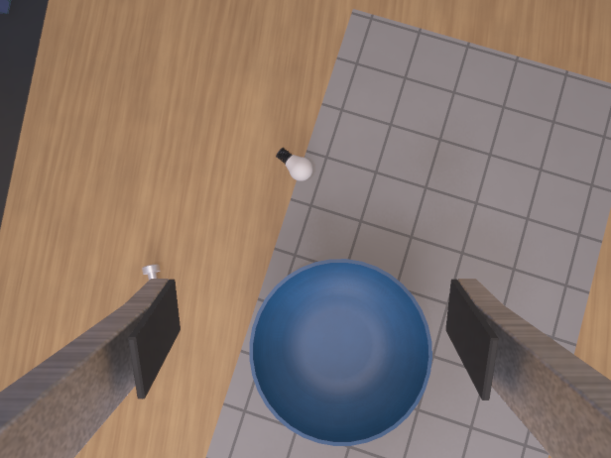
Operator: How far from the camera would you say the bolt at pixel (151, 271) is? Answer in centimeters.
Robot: Around 40.1 cm
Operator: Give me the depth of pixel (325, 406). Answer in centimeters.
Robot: Around 38.7 cm
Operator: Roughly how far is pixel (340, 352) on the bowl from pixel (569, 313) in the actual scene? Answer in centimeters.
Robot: Around 21 cm
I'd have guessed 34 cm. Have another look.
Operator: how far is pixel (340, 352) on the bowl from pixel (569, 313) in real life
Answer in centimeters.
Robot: Around 21 cm
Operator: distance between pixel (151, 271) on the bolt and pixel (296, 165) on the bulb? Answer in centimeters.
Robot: Around 16.1 cm
